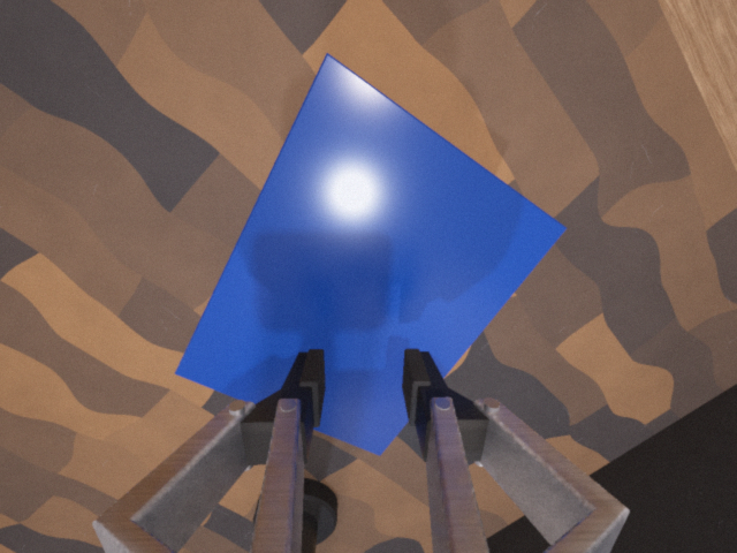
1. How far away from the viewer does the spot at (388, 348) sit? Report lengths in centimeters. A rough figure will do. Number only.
15
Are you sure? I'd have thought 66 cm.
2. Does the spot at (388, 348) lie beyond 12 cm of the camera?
yes
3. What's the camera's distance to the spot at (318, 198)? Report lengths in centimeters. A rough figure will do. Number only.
13
